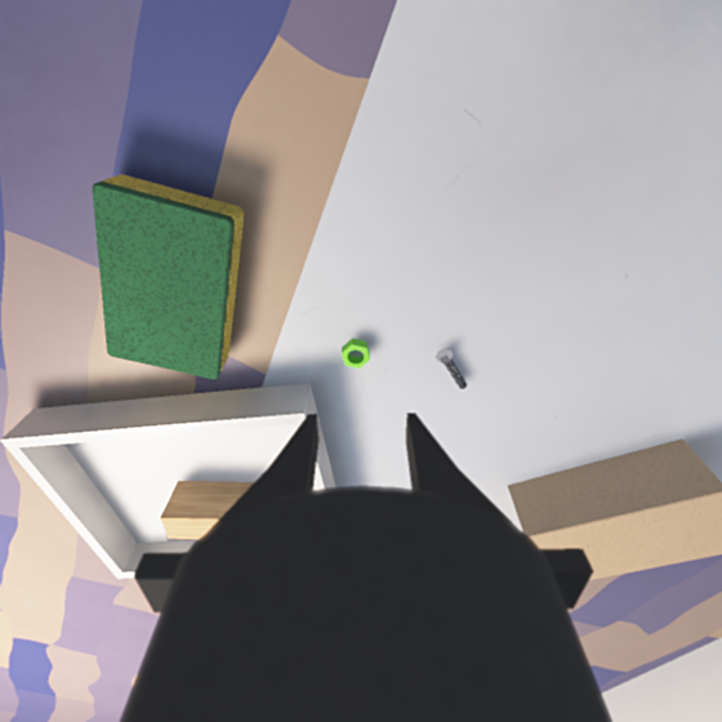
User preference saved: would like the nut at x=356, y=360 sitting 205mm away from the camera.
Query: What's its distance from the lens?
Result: 262mm
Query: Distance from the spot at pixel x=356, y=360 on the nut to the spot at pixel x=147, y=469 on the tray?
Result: 198mm
